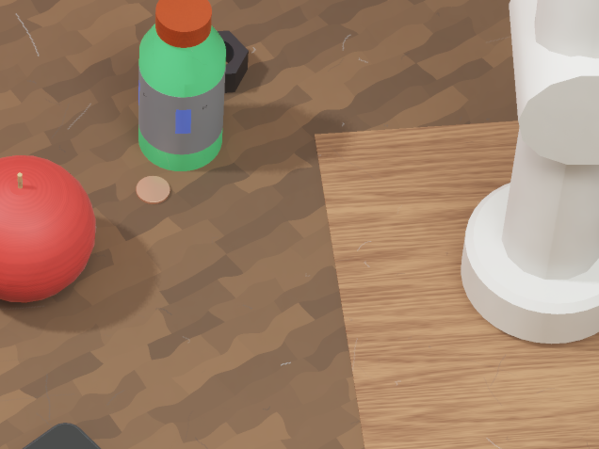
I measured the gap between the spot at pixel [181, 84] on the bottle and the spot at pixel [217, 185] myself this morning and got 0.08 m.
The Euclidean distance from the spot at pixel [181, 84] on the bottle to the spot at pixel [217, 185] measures 0.08 m.
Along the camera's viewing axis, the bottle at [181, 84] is 1.74 m out.
